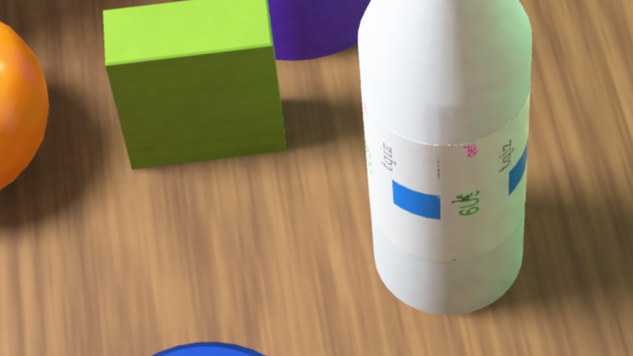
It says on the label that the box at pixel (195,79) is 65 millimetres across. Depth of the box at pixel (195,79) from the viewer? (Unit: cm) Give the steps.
True span = 6.5 cm (from the question)
Edges: (112, 90), (276, 70)
Span in pixels = sqrt((276 - 112)^2 + (90 - 70)^2) = 165 px
Focal length: about 1850 px
Distance from the camera = focal length * true span / span in pixels = 1850 * 6.5 / 165 = 72.9 cm
